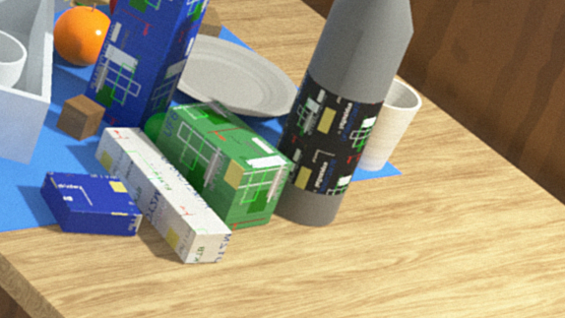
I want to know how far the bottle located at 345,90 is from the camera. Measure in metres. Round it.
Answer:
2.4 meters
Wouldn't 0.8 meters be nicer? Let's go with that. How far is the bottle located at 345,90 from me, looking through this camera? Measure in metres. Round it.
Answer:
2.4 meters
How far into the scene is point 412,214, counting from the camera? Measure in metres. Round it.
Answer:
2.5 meters
